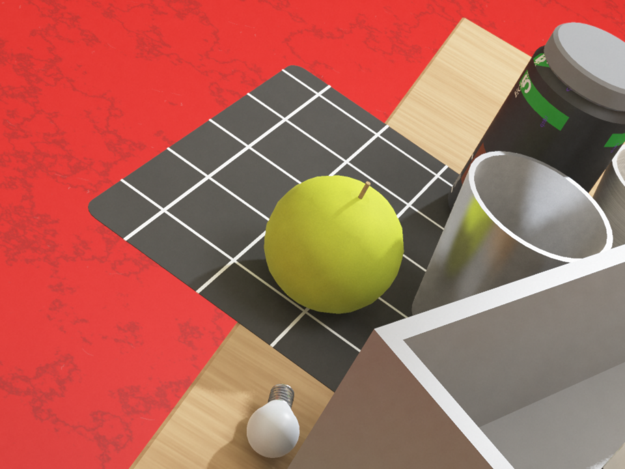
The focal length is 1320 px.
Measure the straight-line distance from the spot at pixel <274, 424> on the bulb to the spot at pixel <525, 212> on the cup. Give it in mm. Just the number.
217
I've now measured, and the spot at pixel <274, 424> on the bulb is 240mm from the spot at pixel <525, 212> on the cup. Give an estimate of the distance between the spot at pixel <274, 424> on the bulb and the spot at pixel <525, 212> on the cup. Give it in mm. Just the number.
240
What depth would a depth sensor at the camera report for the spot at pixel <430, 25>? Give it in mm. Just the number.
2906
